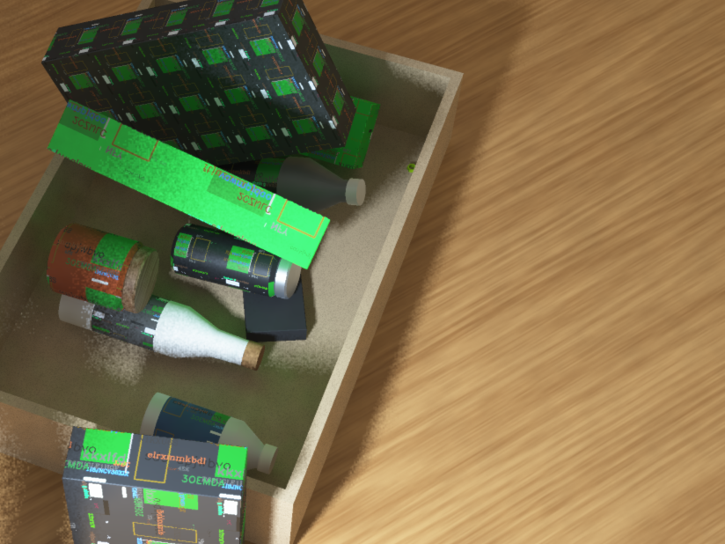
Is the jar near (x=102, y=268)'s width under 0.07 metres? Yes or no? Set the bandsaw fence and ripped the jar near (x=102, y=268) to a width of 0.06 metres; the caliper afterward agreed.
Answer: Yes
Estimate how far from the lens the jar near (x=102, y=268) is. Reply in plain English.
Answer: It's 1.27 metres away.
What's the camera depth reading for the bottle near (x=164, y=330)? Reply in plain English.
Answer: It's 1.31 metres away.
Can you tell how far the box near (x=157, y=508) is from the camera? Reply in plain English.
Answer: The depth is 1.12 metres.
